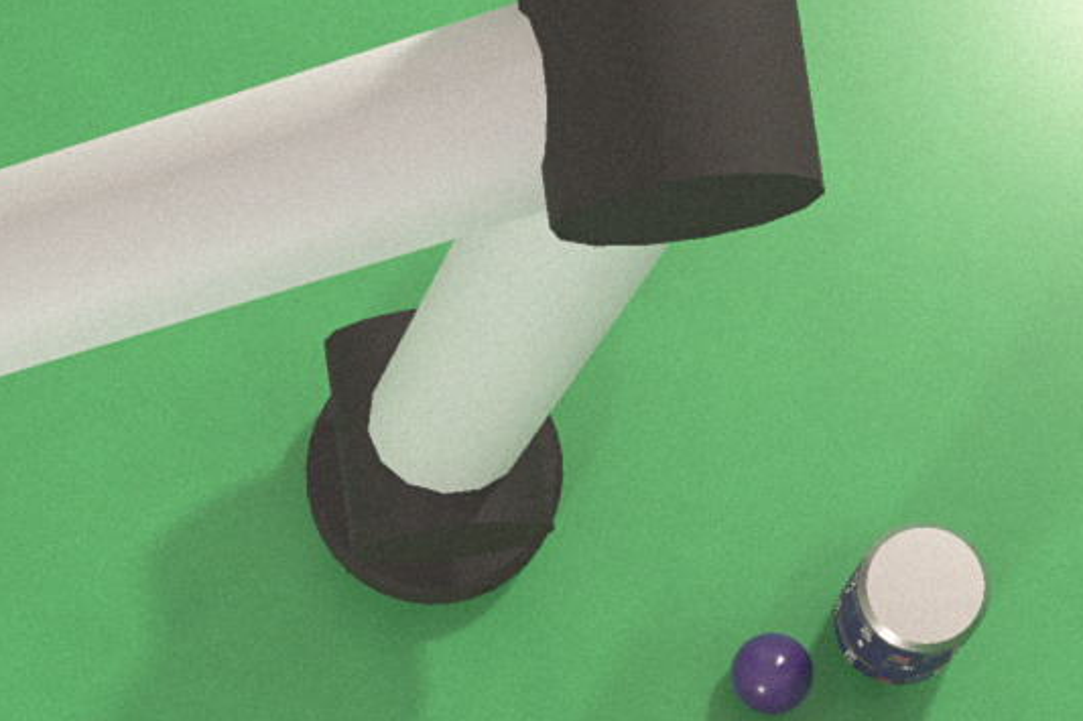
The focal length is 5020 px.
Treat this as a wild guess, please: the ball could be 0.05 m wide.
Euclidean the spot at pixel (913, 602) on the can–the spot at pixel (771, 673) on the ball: 0.1 m.
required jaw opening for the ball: 0.04 m.
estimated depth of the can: 2.47 m.
